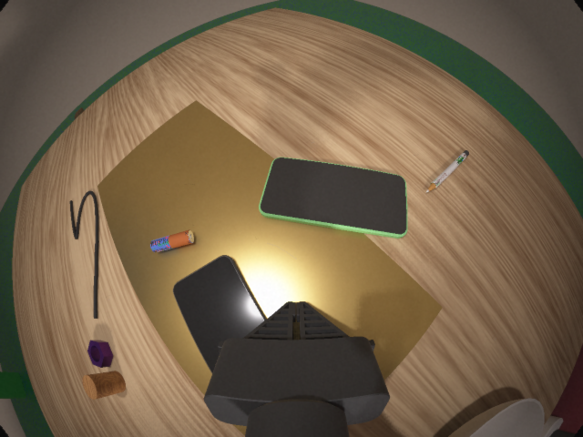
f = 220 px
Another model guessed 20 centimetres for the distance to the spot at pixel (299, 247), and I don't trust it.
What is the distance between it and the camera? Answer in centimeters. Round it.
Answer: 21 centimetres.
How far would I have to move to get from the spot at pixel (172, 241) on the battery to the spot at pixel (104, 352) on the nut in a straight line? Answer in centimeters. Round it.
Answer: 17 centimetres.
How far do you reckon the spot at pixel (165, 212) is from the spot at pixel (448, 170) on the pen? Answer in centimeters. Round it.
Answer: 35 centimetres.
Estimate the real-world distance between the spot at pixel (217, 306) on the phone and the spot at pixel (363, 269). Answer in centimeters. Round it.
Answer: 14 centimetres.
